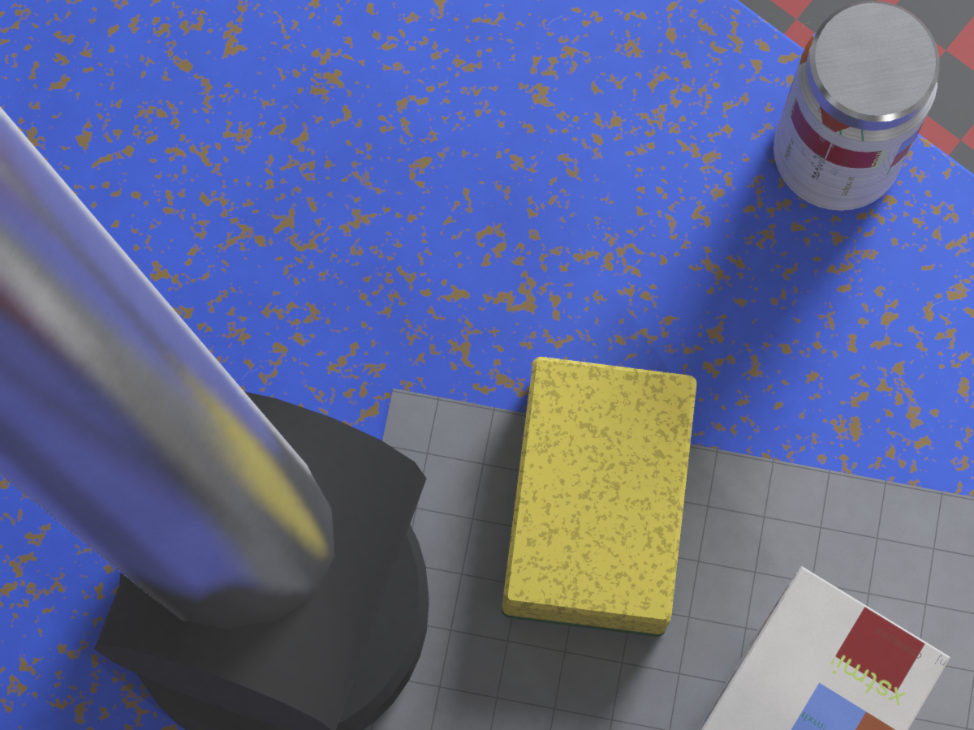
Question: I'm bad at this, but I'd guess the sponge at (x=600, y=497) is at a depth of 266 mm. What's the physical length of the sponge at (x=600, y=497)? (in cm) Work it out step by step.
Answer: Distance from the camera ≈ 117.7 cm
Opposite edges: (584, 627), (617, 366)
Span in the image = √((617 − 584)² + (627 − 366)²) = 263 px
Focal length ≈ 2640 px
Physical span = distance from the camera × span in the image / focal length = 117.7 × 263 / 2640 = 11.7 cm
